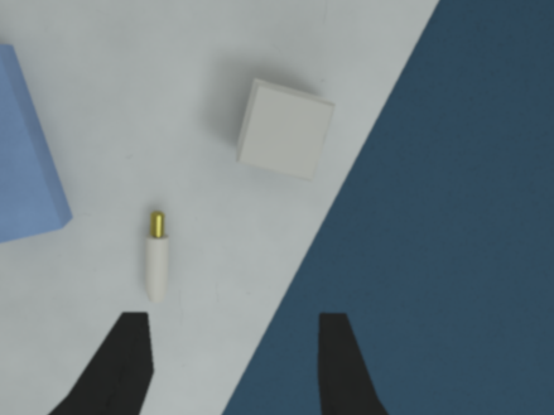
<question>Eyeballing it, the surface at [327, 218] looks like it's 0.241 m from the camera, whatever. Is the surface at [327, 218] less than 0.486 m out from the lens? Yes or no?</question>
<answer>yes</answer>
